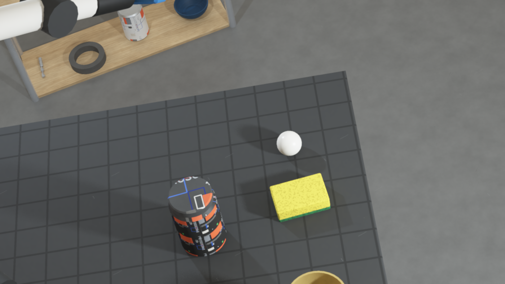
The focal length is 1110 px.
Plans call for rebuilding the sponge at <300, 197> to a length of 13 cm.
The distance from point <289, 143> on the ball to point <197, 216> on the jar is 24 cm.
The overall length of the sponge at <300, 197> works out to 9 cm.
